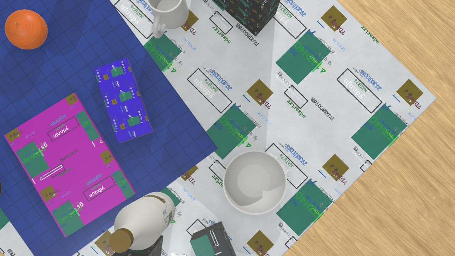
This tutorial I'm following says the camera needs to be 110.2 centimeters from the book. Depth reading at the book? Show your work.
Actual size ~ 24.2 cm
Edge pixels: (39, 114), (100, 215)
Size in the image = sqrt((100 - 39)**2 + (215 - 114)**2) = 118 px
Focal length ~ 440 px
Distance = focal length * actual size / size in the image = 440 * 24.2 / 118 = 90.2 cm
